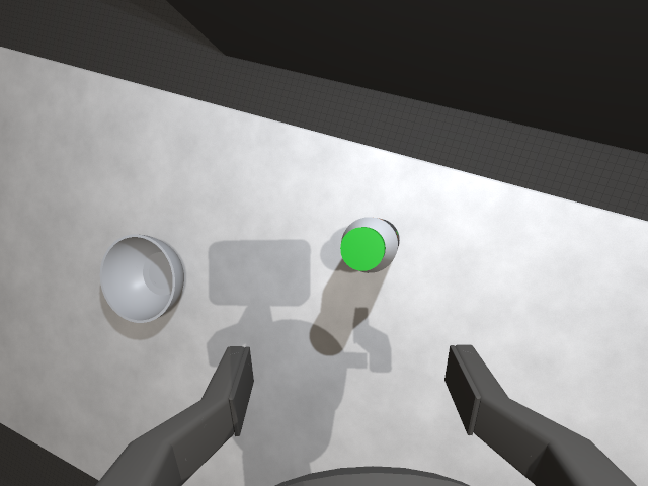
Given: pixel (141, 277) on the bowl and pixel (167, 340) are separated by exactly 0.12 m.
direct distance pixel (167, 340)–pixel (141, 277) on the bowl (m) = 0.12
